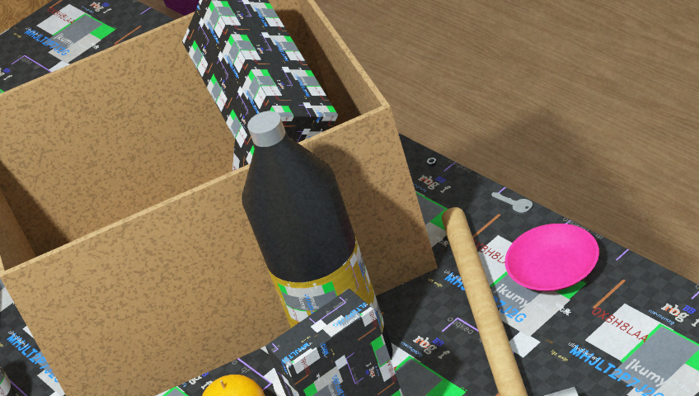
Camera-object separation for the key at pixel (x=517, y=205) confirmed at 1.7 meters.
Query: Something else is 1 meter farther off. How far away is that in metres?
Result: 2.7
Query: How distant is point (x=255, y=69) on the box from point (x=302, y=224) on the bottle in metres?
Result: 0.23
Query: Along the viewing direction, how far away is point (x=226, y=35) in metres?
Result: 1.6
